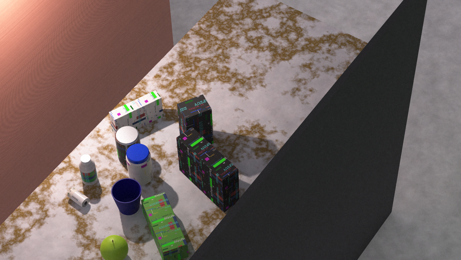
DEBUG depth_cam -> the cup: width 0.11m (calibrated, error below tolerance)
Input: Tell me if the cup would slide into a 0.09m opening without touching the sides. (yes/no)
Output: No
